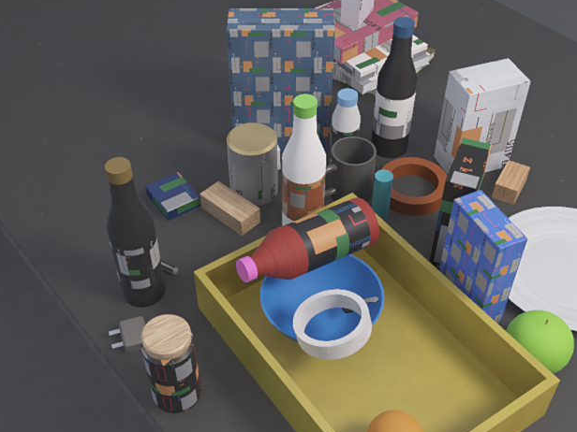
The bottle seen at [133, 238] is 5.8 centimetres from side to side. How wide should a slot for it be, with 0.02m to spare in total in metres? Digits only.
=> 0.078
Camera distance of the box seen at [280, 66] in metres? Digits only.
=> 1.163
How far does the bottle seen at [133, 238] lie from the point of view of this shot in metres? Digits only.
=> 0.969
